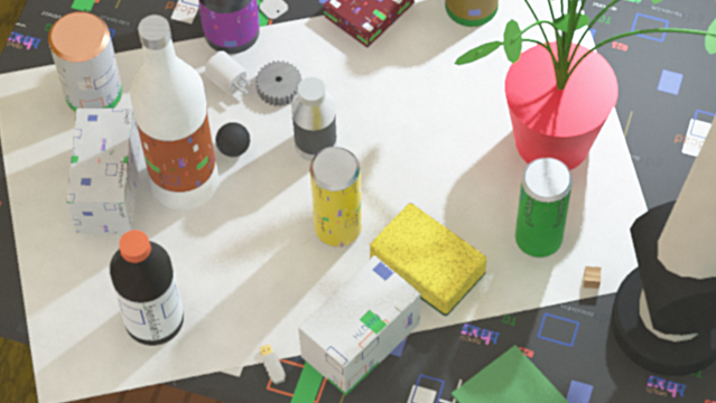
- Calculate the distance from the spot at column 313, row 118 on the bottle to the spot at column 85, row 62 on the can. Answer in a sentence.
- It's about 25 cm.
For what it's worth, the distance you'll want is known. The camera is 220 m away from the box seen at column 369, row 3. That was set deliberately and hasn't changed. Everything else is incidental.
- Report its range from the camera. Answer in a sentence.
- About 219 cm, going by the photo. Is 220 m a typo?
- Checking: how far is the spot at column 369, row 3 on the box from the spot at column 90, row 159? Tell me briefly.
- Close to 38 cm.
